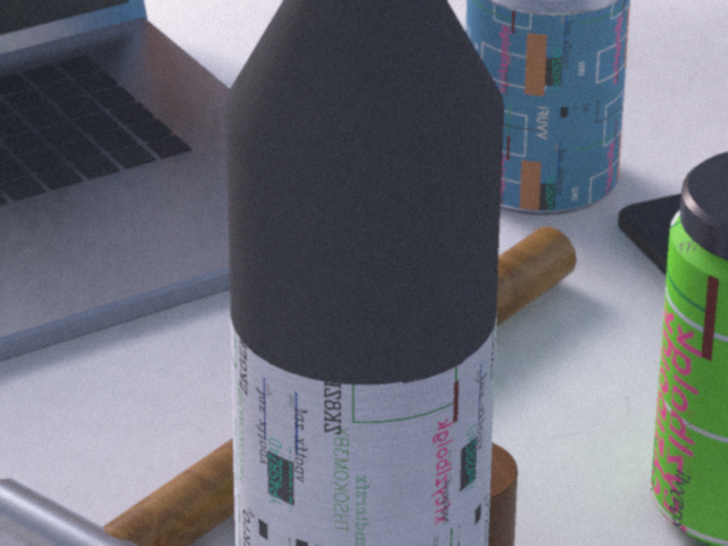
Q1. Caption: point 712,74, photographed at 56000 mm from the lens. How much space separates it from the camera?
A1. It looks closer to 1367 mm, so I'd double-check that 56000 mm.

